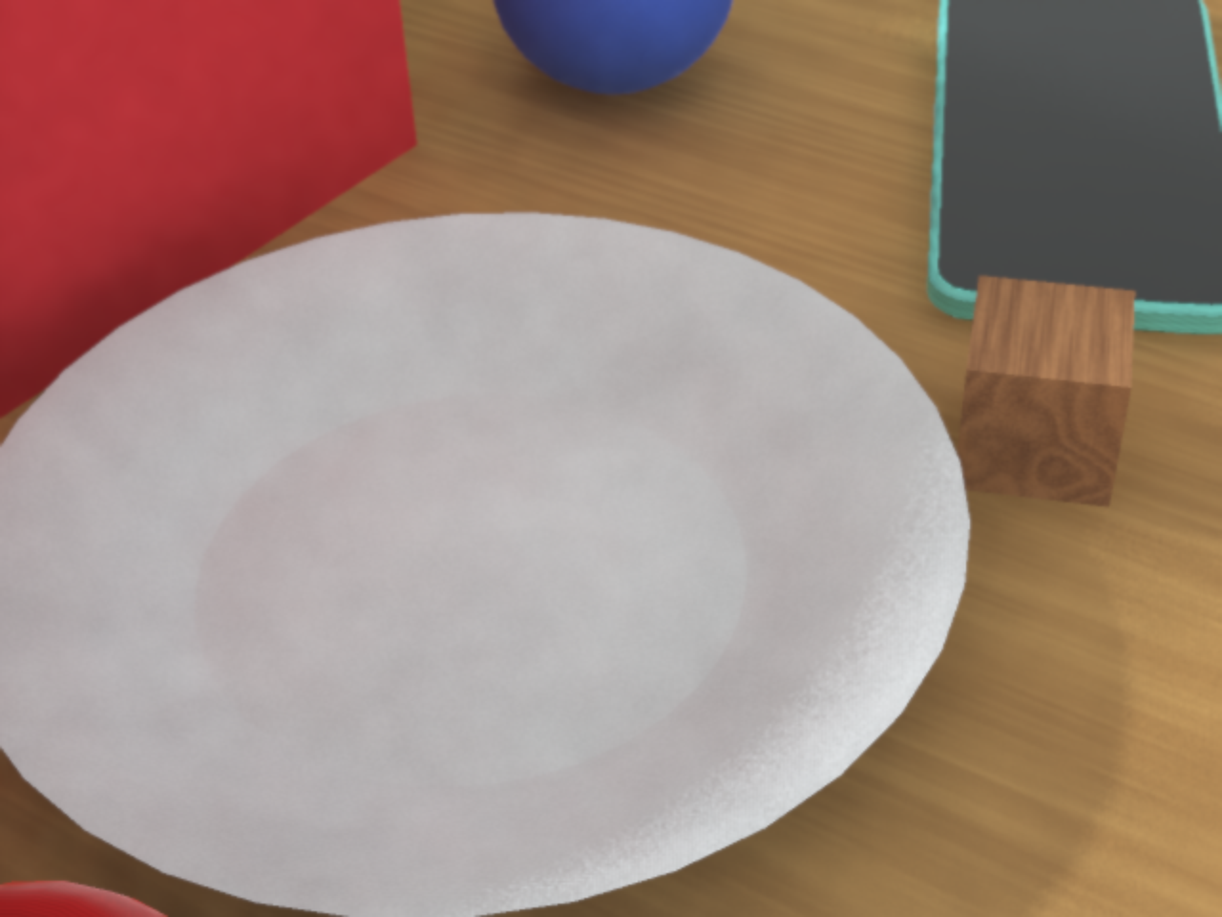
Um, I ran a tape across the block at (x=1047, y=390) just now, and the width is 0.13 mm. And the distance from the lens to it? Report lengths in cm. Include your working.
0.13 mm can't be right, so I'll go by the picture.
Physical size: about 3.2 cm
Edge pixels: (965, 381), (1128, 399)
Size in pixels = sqrt((1128 - 965)^2 + (399 - 381)^2) = 164 px
Focal length: about 1920 px
Distance from the camera = focal length * physical size / size in pixels = 1920 * 3.2 / 164 = 37.5 cm
